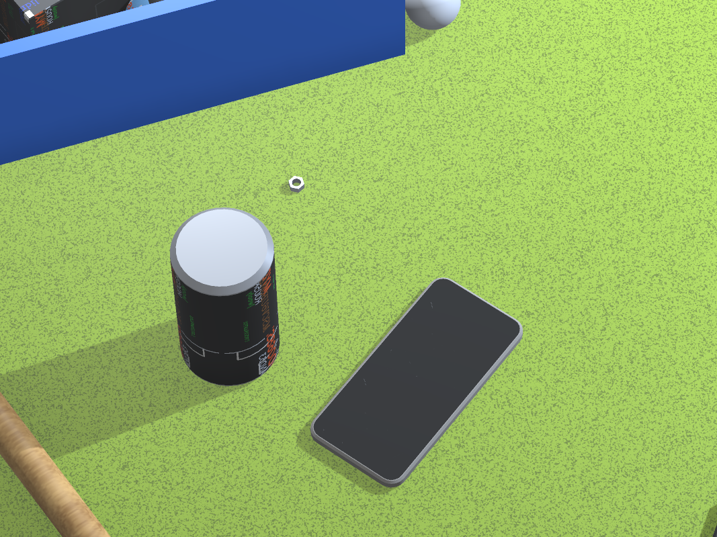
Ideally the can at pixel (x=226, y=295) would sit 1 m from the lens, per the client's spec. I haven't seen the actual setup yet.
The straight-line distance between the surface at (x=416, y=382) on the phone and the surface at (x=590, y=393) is 0.11 m.
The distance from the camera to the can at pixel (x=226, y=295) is 1.96 m.
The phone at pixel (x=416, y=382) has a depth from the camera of 2.05 m.
